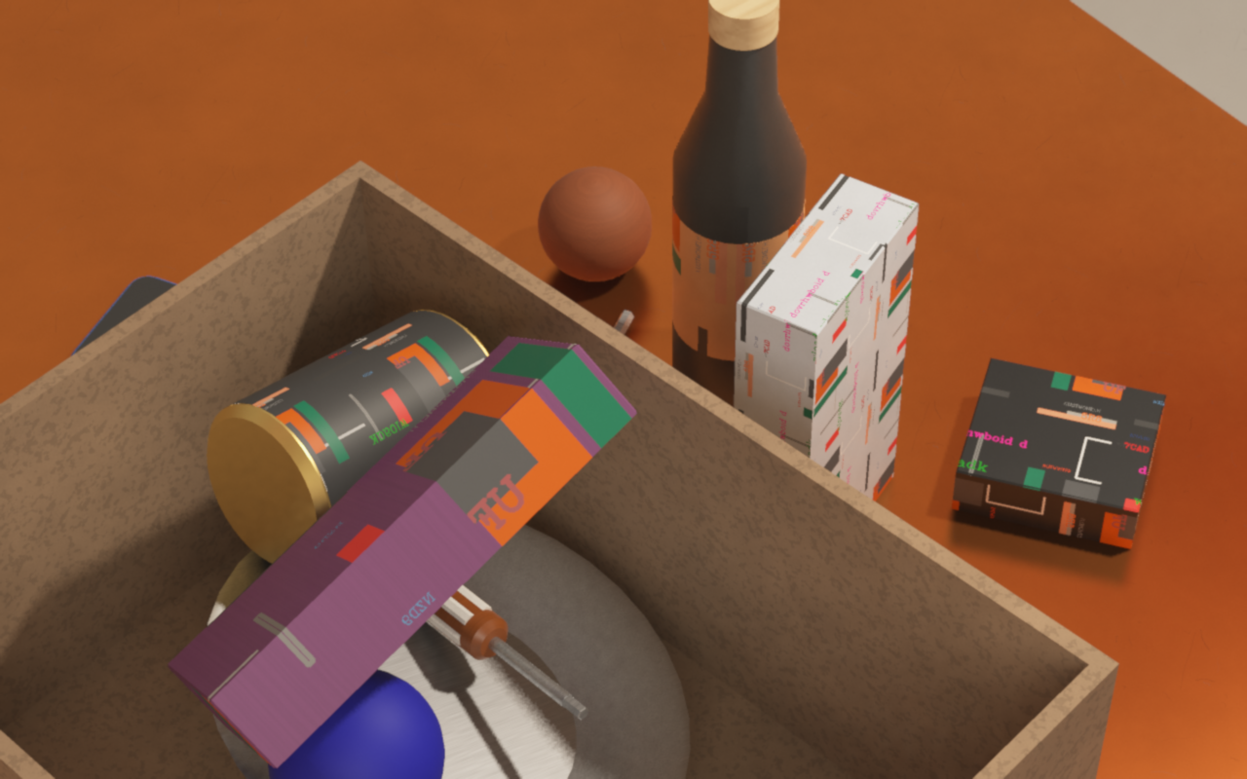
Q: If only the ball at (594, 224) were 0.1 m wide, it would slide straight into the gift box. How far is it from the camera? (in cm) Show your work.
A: Real size ≈ 5.5 cm
Opposite edges: (538, 223), (651, 223)
Size in pixels = 651 - 538 = 113 px
Focal length ≈ 2690 px
Depth = focal length × real size / size in pixels = 2690 × 5.5 / 113 = 130.9 cm
